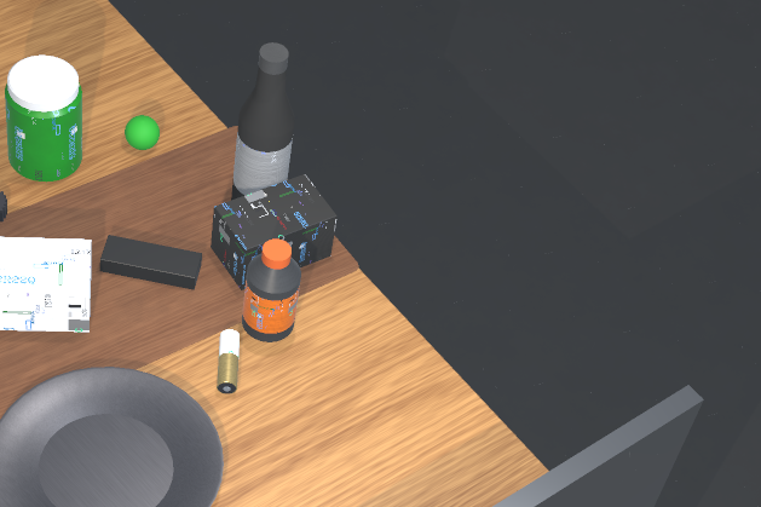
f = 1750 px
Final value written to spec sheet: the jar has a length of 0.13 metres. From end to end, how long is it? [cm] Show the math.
Real size = 13.0 cm, as given
Answer: 13.0 cm
